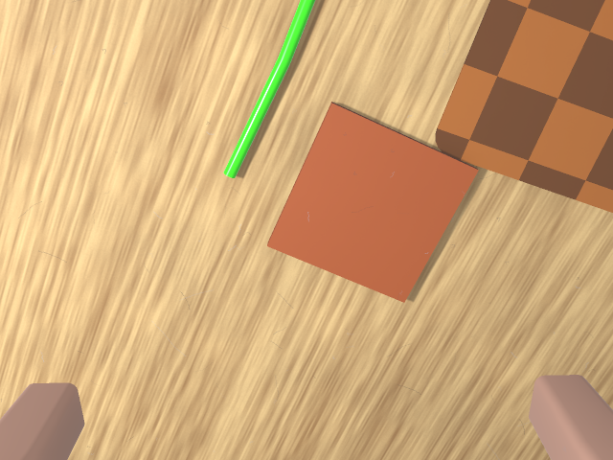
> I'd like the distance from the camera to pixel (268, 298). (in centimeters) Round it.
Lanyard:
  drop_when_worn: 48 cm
31
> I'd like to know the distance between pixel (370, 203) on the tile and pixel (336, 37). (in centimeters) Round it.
8
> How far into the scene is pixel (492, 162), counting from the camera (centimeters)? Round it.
29
